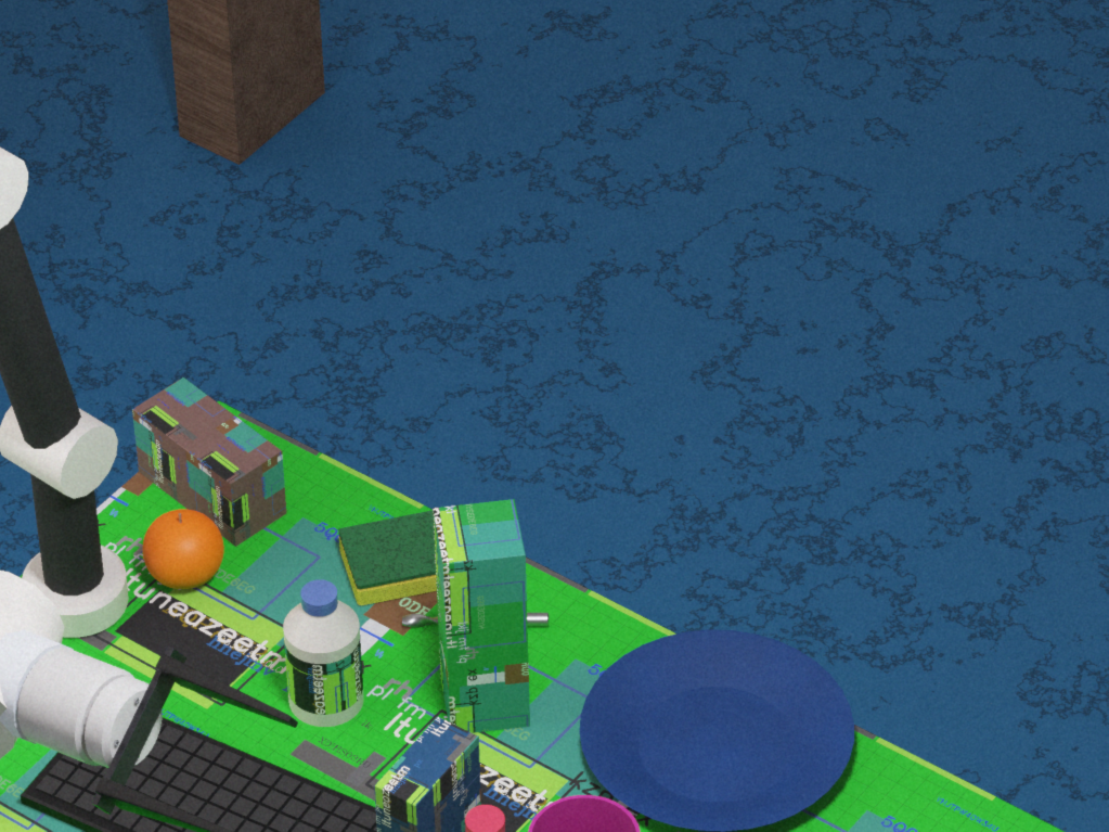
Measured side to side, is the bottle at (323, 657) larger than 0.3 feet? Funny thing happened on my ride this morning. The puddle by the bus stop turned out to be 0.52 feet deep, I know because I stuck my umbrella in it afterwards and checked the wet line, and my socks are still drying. No.
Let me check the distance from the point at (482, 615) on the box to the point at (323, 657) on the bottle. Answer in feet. roughly 0.5 feet
